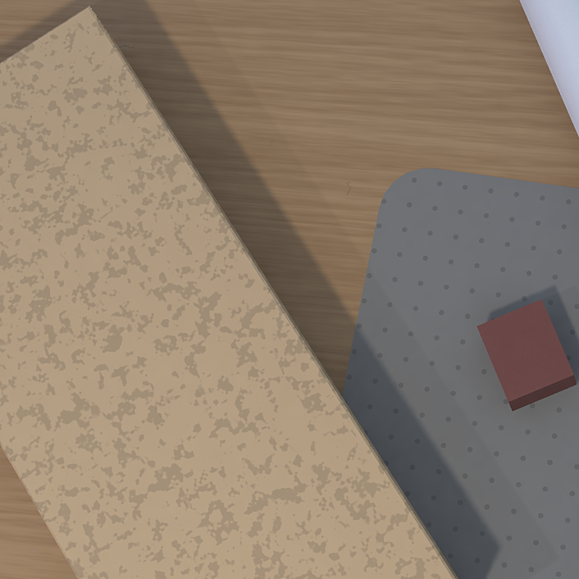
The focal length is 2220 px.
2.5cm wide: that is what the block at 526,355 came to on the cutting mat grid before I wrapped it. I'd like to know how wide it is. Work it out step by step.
Real span ~ 2.5 cm (your figure)
Answer: 2.5 cm
